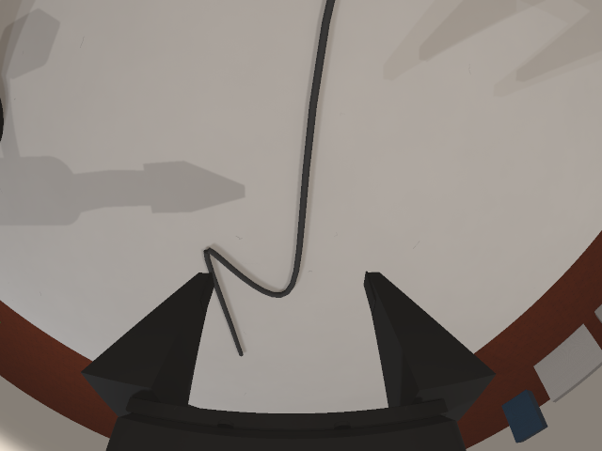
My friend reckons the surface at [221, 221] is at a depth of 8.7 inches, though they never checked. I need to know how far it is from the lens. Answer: 10 inches
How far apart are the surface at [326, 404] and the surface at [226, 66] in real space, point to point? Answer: 19.2 inches
